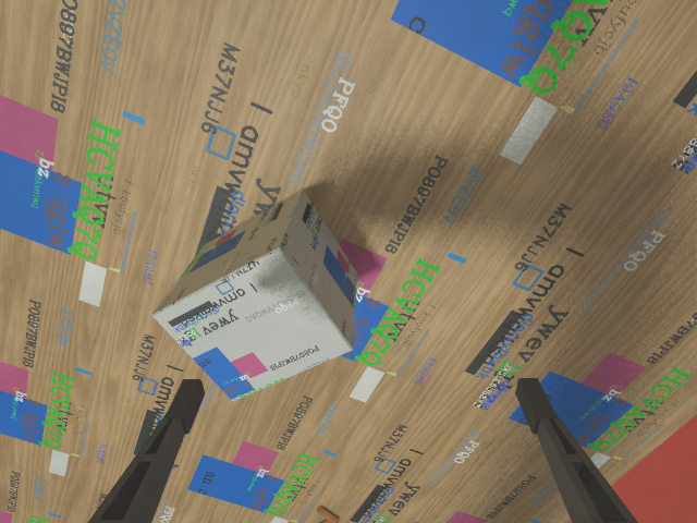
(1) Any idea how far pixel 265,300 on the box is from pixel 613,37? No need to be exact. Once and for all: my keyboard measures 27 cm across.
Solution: approx. 21 cm
